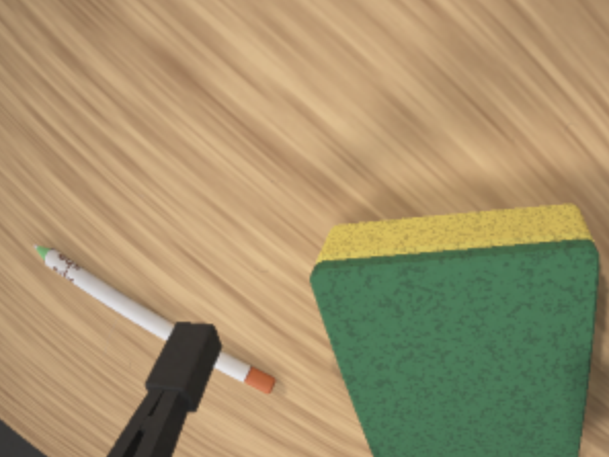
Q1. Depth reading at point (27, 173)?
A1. 16.9 centimetres.

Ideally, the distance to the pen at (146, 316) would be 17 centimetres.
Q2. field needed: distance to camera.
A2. 17.9 centimetres.

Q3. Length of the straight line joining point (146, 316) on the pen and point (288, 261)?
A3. 6.5 centimetres.

